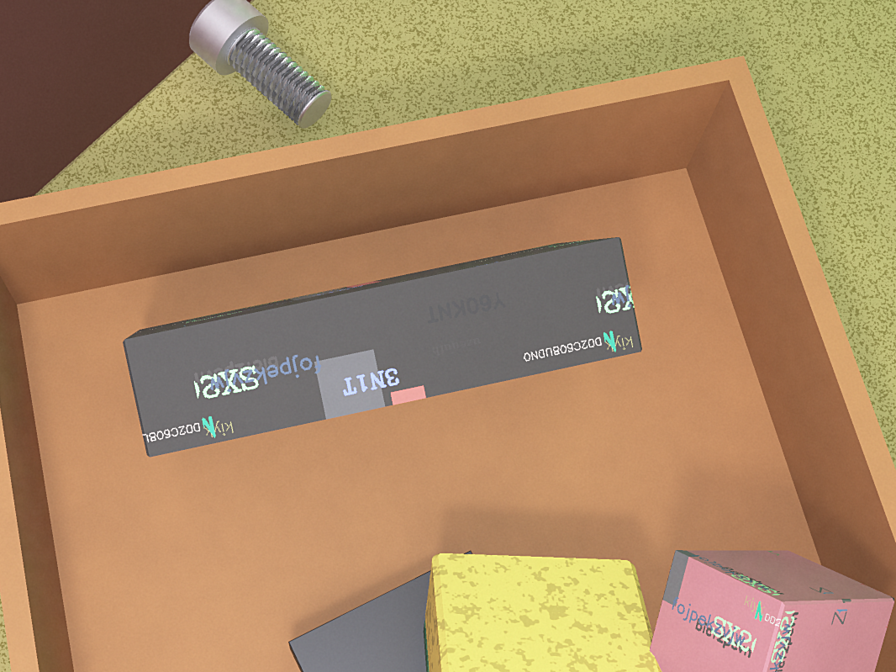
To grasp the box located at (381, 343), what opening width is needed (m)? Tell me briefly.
Something like 0.042 m.
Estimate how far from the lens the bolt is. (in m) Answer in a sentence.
I'd say 0.6 m.
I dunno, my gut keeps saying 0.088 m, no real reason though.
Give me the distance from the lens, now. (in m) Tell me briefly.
Somewhere near 0.6 m.
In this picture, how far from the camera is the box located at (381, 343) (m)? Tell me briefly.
Roughly 0.48 m.
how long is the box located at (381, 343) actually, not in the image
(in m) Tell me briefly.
About 0.169 m.
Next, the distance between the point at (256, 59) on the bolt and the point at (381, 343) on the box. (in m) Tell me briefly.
Roughly 0.176 m.
